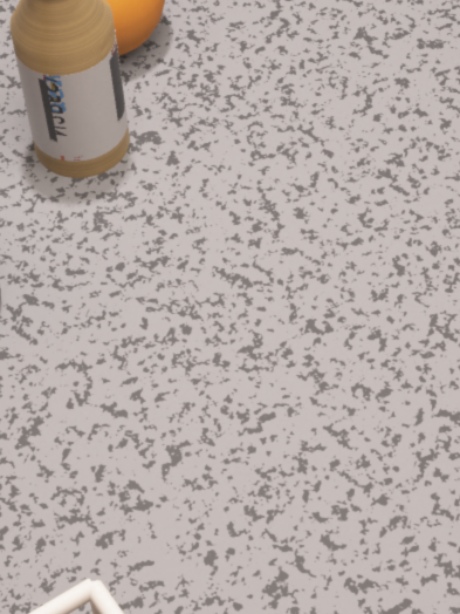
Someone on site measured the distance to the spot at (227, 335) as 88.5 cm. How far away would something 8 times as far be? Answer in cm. 708 cm
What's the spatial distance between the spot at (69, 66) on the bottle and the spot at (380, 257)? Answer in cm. ~19.7 cm
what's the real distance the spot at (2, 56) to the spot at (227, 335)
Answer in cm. ~25.8 cm
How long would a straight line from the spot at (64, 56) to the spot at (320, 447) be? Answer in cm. ~24.6 cm
